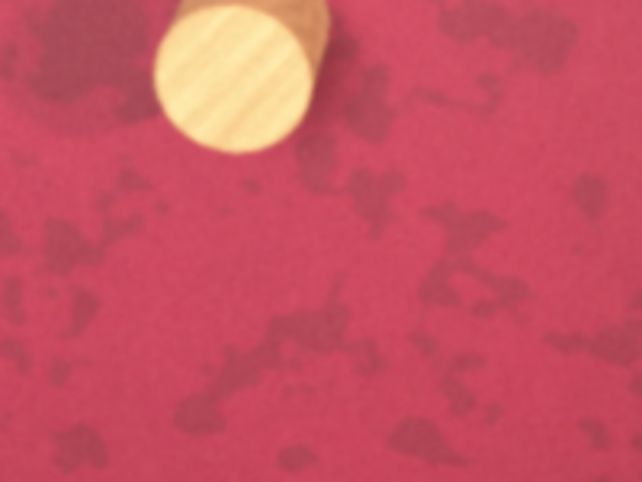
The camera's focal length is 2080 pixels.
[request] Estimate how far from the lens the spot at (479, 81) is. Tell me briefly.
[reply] The camera sees the spot at (479, 81) at a depth of 30 centimetres.
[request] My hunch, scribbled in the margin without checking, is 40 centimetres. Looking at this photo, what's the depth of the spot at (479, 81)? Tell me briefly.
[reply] The spot at (479, 81) sits 30 centimetres from the camera.
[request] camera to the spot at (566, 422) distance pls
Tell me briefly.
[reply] The distance between the lens and the spot at (566, 422) is 32.4 centimetres.
